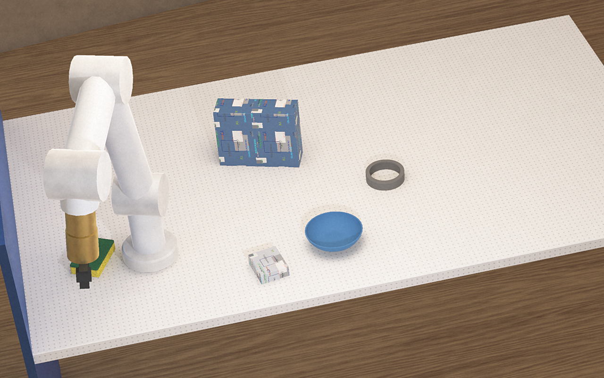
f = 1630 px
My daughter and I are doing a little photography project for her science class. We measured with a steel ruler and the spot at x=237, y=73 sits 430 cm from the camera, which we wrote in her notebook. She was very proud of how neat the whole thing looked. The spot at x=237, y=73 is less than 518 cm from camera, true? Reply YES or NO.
YES
